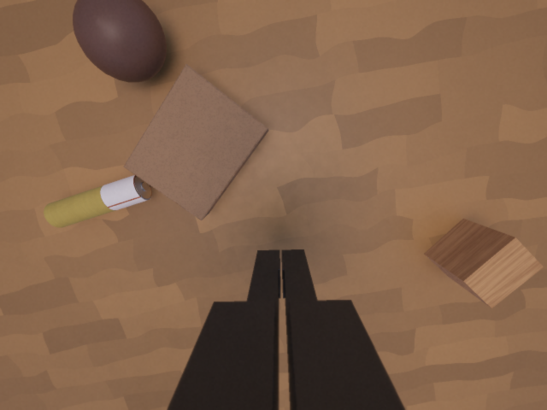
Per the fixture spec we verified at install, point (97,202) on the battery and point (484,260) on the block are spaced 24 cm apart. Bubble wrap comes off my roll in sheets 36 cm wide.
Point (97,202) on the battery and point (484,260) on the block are 24 cm apart.
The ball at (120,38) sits 11.5 cm from the camera.
